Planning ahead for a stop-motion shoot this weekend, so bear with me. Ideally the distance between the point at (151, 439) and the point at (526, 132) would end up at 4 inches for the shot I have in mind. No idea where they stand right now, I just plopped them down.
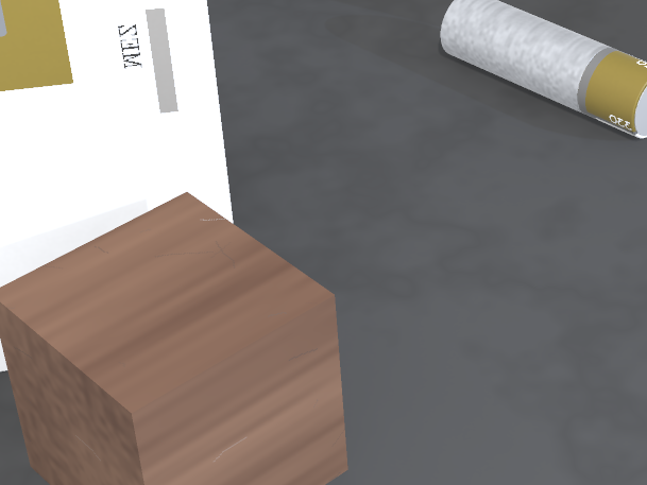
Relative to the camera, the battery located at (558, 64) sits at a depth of 13.5 inches.
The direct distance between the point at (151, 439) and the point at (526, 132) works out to 5.2 inches.
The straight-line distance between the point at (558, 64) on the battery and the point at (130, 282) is 4.8 inches.
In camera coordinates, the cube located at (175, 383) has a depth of 9.4 inches.
